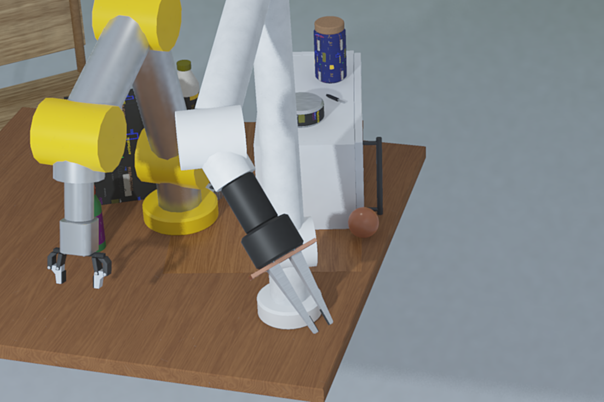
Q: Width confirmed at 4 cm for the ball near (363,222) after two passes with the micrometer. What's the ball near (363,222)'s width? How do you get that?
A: Real size = 4.0 cm, as given
Answer: 4.0 cm
